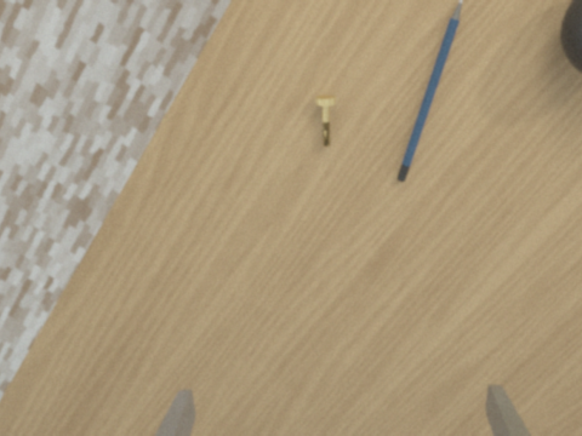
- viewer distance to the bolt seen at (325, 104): 382 millimeters.
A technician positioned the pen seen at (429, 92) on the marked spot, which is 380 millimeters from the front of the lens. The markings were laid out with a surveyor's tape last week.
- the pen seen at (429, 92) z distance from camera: 380 millimeters.
